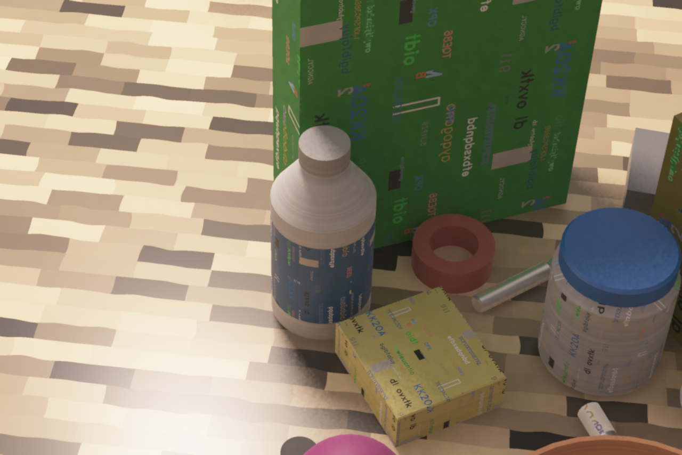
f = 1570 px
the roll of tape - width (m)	0.053
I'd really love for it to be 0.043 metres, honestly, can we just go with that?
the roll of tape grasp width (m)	0.053
